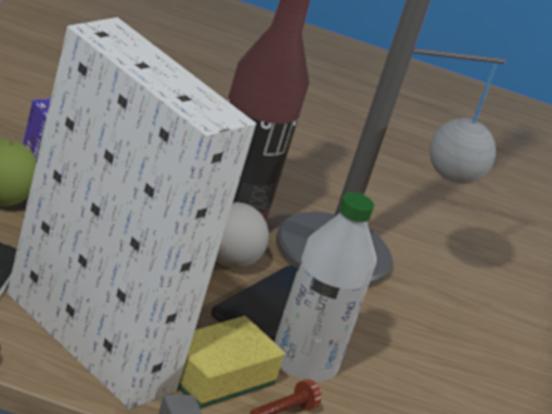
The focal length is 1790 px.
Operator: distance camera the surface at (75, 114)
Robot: ~5.2 ft
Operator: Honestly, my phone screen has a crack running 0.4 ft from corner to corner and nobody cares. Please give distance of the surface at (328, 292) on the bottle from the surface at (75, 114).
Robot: ~1 ft
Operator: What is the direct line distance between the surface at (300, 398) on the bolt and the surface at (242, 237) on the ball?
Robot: ~0.7 ft
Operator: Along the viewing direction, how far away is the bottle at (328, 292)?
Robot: ~5.5 ft
